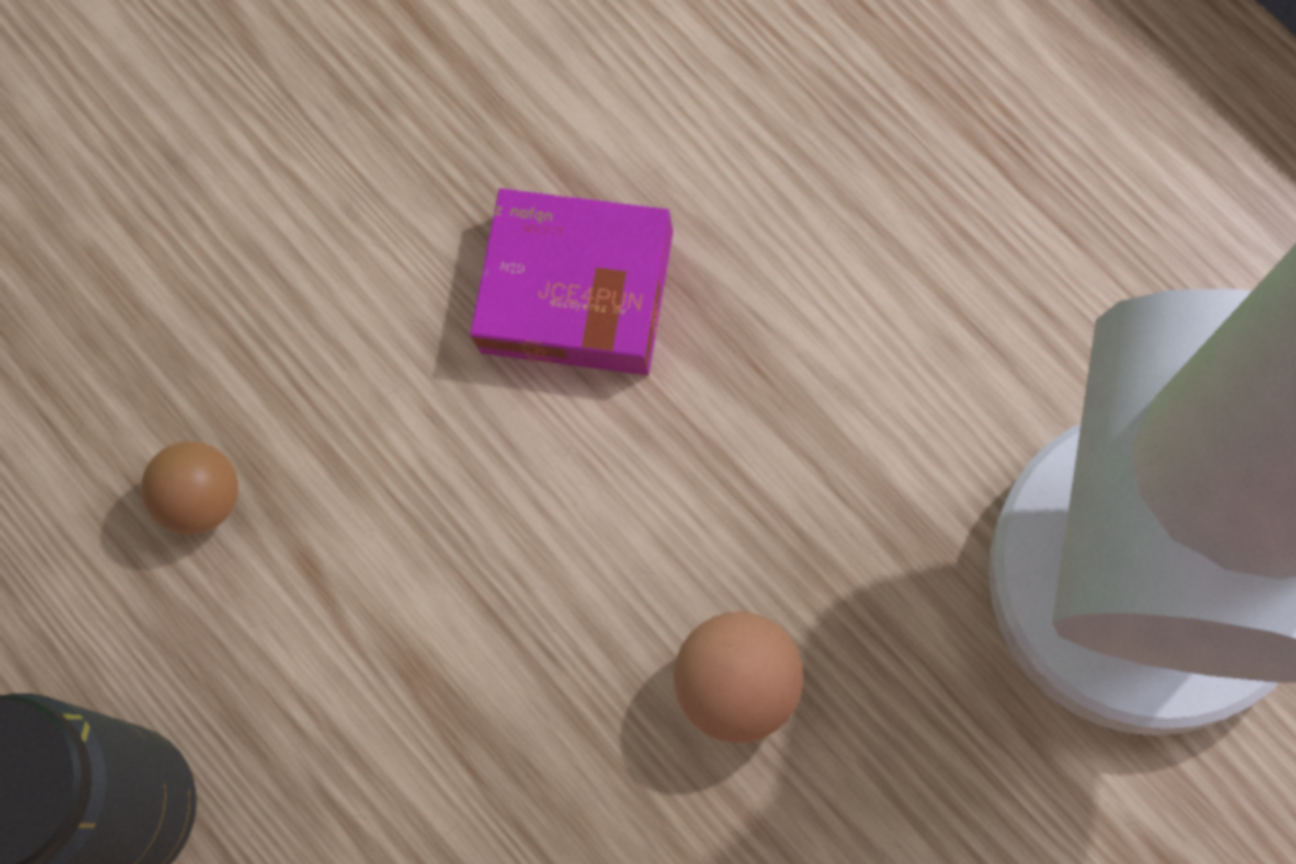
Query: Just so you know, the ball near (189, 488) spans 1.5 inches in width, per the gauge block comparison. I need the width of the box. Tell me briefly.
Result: 3.1 inches wide.
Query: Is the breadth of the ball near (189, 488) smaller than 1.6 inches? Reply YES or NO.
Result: YES.
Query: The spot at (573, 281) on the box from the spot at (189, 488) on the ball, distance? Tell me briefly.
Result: It comes to 7.1 inches.
